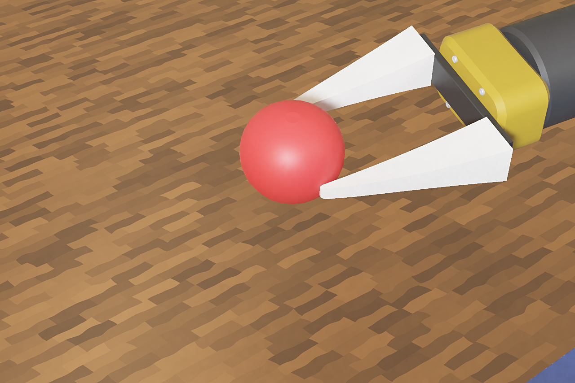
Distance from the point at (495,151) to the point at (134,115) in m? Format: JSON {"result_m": 2.022}
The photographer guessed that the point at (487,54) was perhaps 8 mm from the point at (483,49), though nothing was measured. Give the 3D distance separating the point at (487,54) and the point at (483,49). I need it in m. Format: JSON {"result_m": 0.006}
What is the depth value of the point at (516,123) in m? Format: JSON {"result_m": 0.792}
